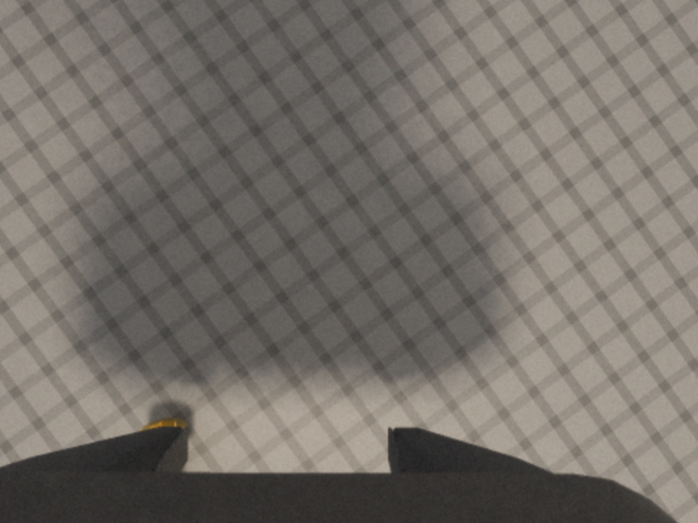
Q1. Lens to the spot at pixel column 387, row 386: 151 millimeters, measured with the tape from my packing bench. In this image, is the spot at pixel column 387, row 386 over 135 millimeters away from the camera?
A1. yes

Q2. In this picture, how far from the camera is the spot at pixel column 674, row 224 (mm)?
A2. 155 millimeters

